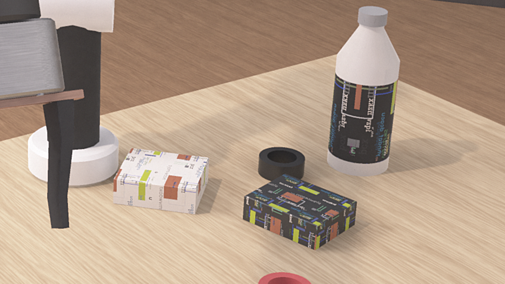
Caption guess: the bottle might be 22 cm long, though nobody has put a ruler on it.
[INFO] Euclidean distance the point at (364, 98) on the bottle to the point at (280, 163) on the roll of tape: 11 cm
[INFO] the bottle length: 18 cm
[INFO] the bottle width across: 7 cm
